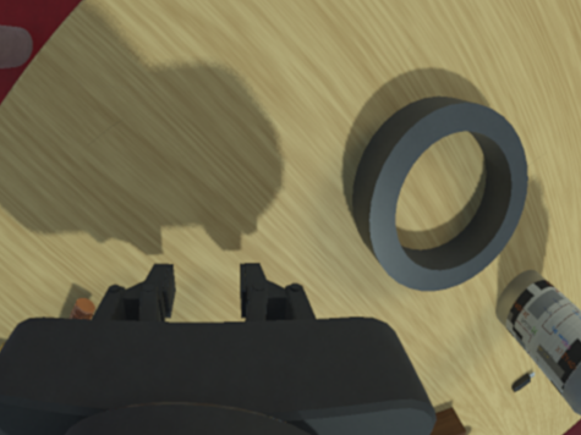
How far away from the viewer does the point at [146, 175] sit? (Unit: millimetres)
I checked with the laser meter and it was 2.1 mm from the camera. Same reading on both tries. Roughly 167 mm. The 2.1 mm figure must have the wrong number or unit.
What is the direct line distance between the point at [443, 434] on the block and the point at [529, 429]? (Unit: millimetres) 252 mm
